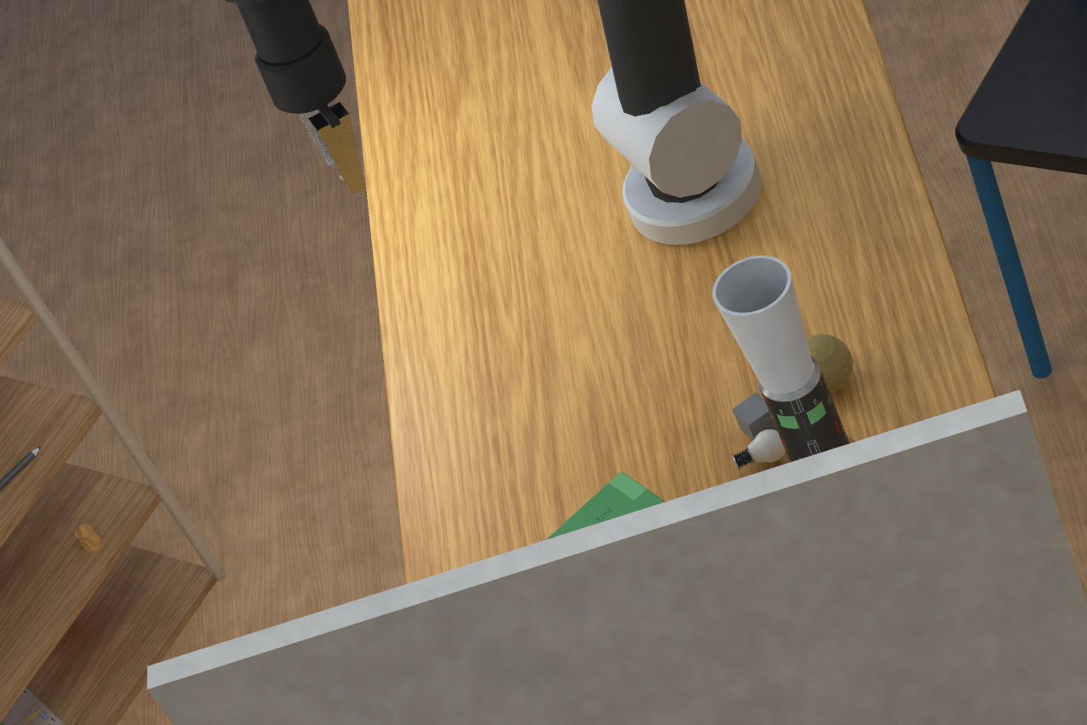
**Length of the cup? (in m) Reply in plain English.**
0.12 m.

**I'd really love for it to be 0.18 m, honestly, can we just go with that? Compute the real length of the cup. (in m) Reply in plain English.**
Around 0.12 m long.

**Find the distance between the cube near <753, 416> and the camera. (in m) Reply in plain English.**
2.52 m or so.

